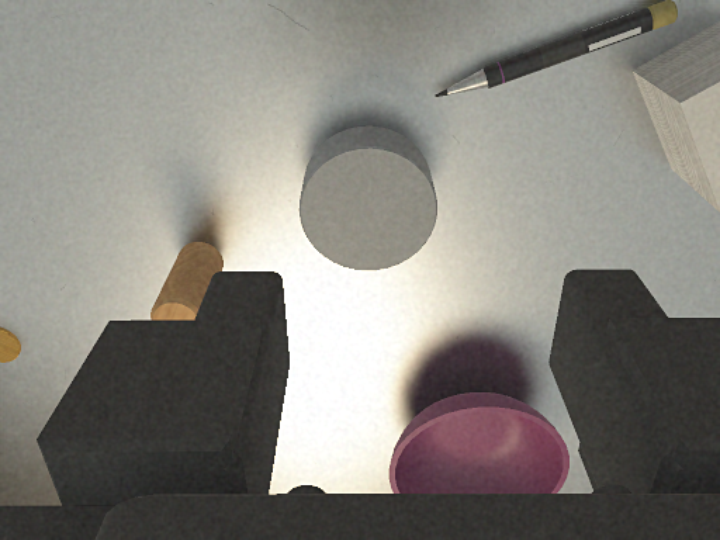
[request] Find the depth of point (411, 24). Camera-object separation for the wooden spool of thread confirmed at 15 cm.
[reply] 22.2 cm
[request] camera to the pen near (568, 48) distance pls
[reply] 21.9 cm
